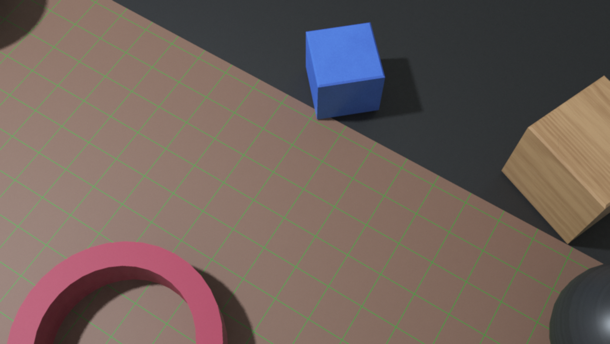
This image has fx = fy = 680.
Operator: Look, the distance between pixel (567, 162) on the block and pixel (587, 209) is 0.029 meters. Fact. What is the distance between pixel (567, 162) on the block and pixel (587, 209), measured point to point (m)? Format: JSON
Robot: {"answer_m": 0.029}
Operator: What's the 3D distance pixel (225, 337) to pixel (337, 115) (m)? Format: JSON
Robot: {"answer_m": 0.163}
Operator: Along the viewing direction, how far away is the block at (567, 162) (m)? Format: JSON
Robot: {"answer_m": 0.377}
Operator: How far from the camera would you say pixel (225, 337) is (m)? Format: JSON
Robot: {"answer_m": 0.386}
